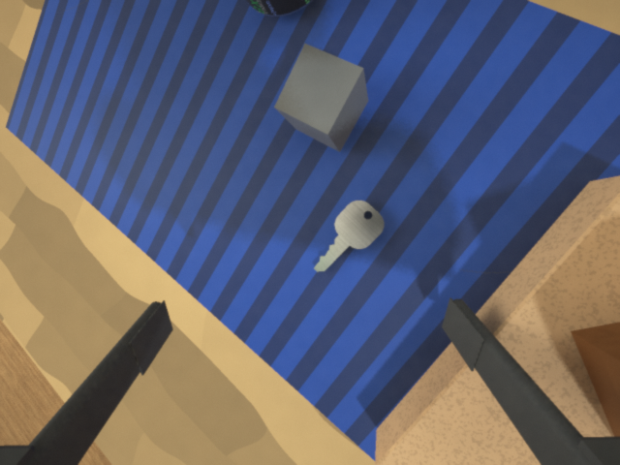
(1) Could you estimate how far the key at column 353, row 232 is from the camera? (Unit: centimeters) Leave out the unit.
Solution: 11.7
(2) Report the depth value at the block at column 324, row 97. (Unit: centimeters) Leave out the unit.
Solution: 9.5
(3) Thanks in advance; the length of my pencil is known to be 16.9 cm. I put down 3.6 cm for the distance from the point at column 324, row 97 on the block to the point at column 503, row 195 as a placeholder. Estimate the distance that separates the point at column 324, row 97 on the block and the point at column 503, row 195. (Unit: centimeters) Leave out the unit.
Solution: 8.3
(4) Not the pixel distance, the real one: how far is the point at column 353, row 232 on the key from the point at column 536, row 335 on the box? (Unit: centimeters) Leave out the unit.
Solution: 7.4
